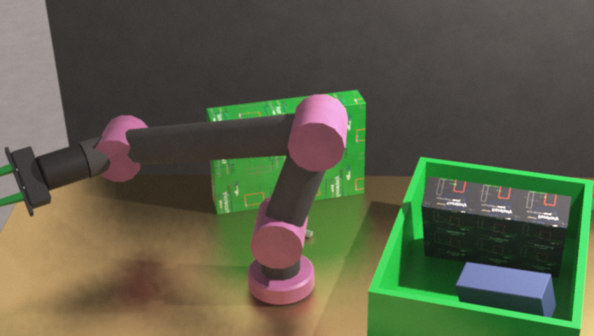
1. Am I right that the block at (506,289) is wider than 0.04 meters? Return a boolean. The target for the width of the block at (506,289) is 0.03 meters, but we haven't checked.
True
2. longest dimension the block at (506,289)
0.14 meters
